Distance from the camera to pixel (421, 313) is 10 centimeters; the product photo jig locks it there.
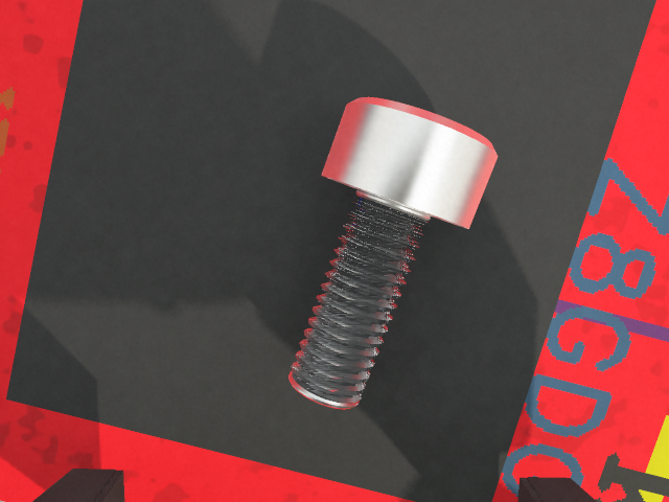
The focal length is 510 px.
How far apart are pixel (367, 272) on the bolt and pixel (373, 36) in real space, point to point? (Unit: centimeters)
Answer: I get 4 centimeters.
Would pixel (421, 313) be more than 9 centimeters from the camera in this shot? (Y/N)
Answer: Y
